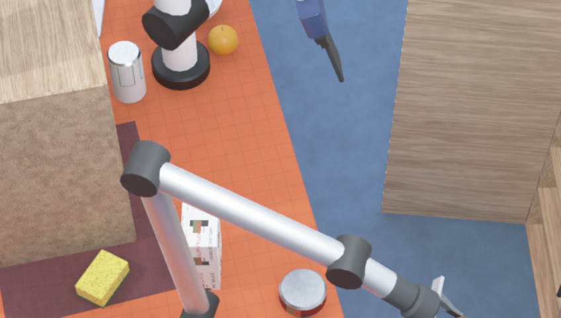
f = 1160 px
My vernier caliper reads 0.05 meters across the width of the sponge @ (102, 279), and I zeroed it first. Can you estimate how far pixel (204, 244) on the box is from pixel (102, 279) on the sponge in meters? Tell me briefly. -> 0.17 meters
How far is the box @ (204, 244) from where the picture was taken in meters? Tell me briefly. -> The camera is 1.55 meters from the box @ (204, 244).
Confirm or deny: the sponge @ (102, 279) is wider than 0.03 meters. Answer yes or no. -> yes
